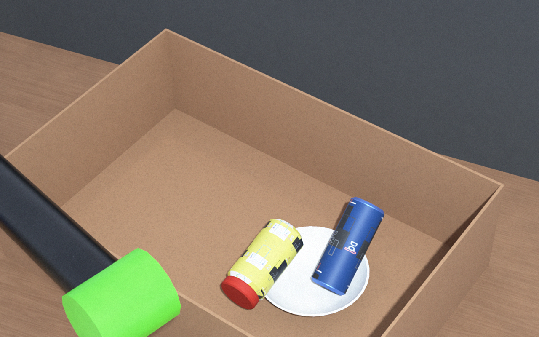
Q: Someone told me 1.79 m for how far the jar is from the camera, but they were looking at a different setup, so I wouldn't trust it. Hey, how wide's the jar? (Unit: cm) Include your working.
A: Depth ≈ 145.8 cm
Edges: (245, 249), (279, 276)
Size in the image = √((279 - 245)² + (276 - 249)²) = 43 px
Focal length ≈ 1060 px
Physical size = depth · size in the image / focal length = 145.8 · 43 / 1060 = 5.9 cm
